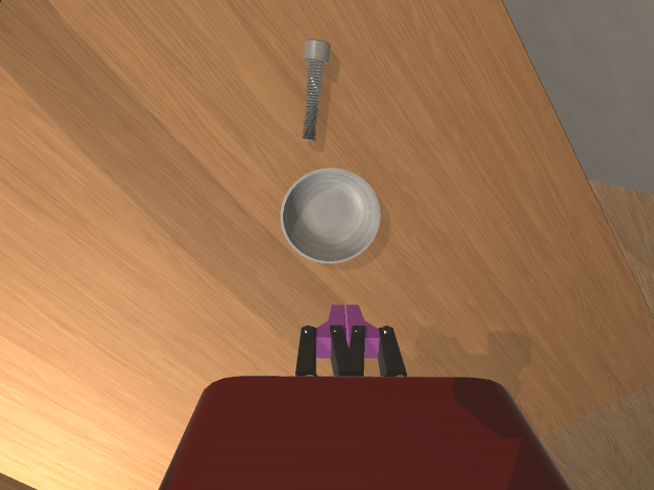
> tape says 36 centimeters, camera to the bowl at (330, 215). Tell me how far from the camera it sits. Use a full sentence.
The depth of the bowl at (330, 215) is 36 centimeters.
